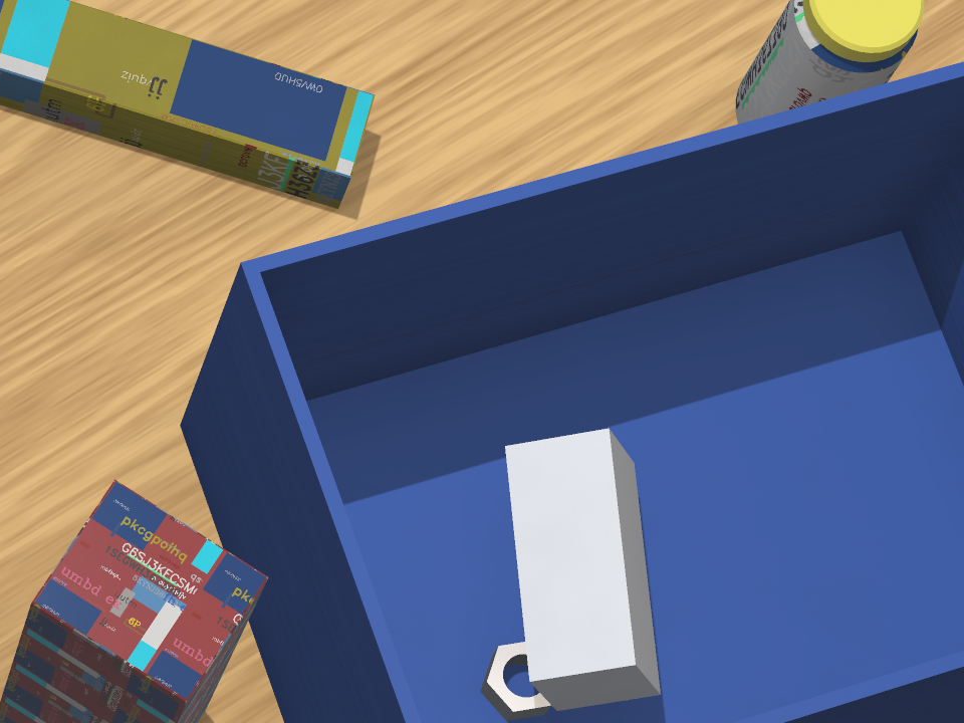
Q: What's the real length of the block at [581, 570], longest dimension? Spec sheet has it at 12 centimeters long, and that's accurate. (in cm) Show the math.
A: True size ≈ 12.0 cm, as given
So the length is 12.0 cm.
